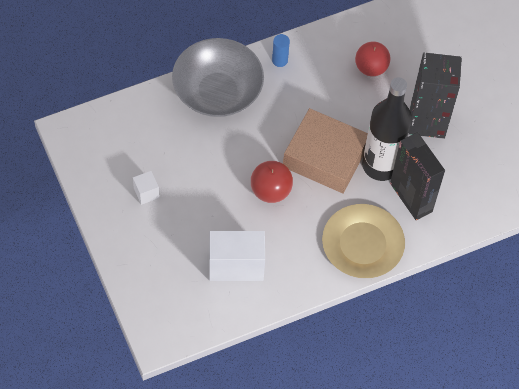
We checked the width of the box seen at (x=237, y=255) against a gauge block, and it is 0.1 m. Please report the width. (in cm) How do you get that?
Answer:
Real span = 10.0 cm, as given
No estimate is needed, so the answer is 10.0 cm.
